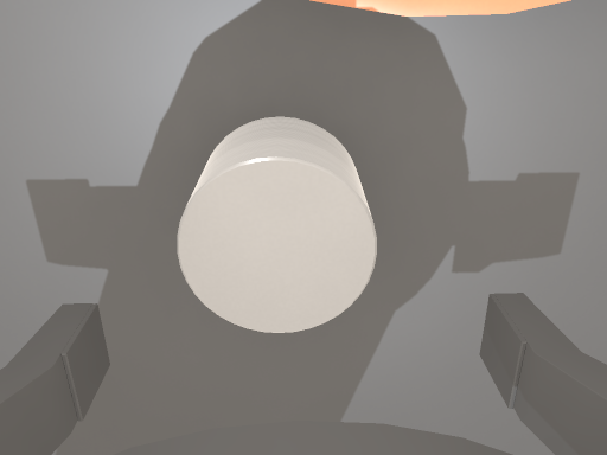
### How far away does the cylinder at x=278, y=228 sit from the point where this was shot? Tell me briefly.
Roughly 9.9 cm.

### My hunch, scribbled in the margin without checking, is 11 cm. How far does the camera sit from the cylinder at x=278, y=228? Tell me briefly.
Maybe 9.9 cm.

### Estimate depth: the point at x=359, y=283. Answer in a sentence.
It's about 10.5 cm away.

